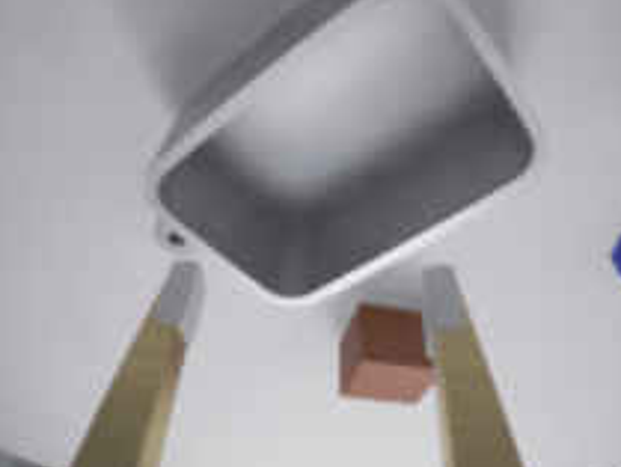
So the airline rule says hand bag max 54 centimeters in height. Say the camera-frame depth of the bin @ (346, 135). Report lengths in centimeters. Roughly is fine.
23 centimeters

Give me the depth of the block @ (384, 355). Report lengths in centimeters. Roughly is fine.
28 centimeters

